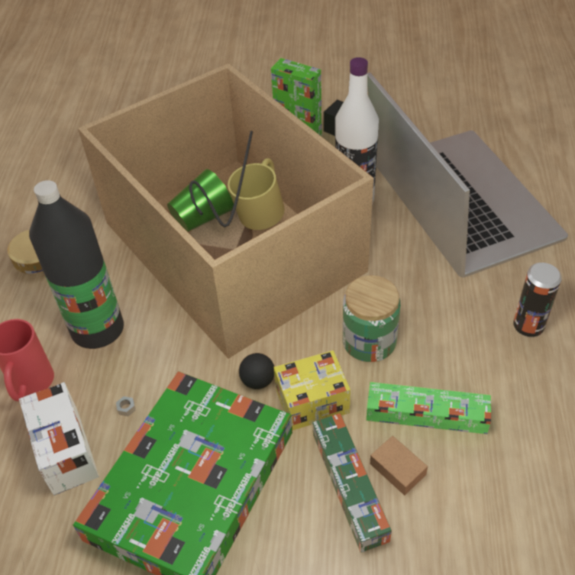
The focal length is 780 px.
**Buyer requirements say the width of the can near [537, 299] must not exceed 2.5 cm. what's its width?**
5.2 cm

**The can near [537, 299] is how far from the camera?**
122.5 cm

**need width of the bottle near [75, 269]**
8.7 cm

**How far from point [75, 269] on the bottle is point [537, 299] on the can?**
69.9 cm

